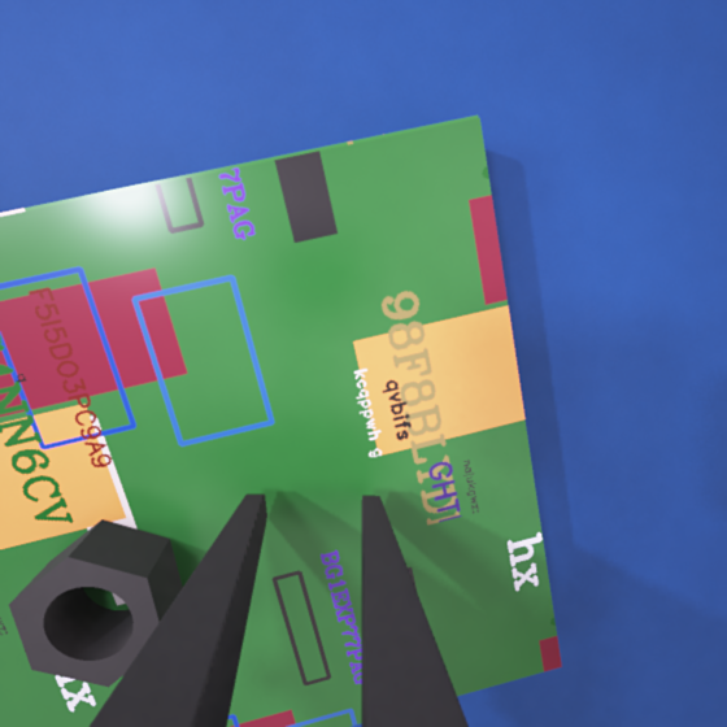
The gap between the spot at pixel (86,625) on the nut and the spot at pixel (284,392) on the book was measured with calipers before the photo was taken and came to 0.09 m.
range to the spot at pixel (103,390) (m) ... 0.13
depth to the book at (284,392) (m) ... 0.13
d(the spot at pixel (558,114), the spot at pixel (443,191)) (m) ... 0.06
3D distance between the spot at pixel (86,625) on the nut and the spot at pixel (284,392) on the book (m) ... 0.09
